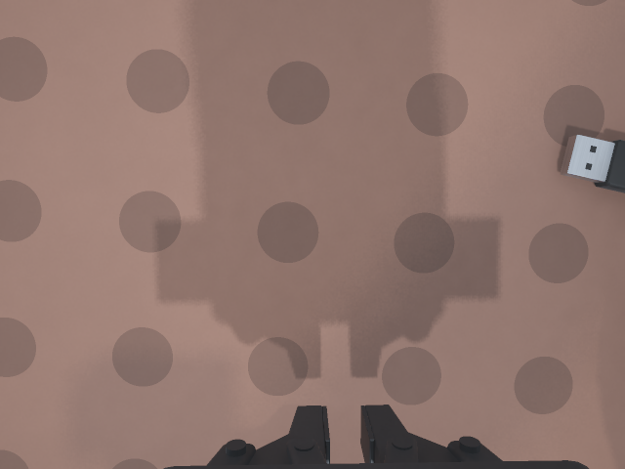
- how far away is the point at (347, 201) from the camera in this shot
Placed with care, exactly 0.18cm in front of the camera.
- That 0.18cm doesn't fit this picture. I'd estimate 13.9cm.
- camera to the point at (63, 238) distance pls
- The point at (63, 238) sits about 13.9cm away.
